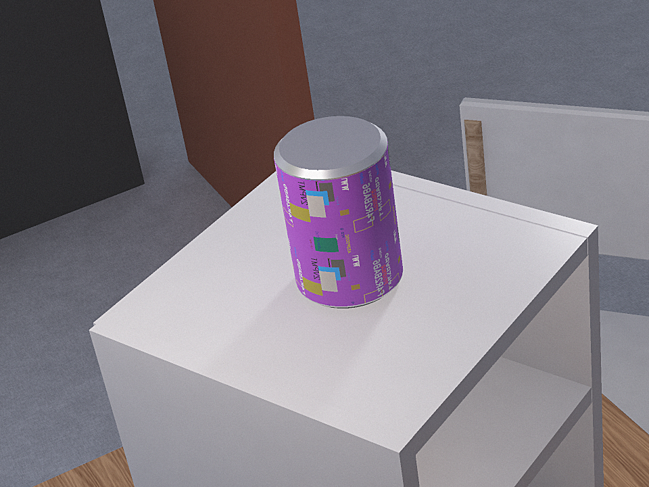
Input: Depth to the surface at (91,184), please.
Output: 3669 mm.
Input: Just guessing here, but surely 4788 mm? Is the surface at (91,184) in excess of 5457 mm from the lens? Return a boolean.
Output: False
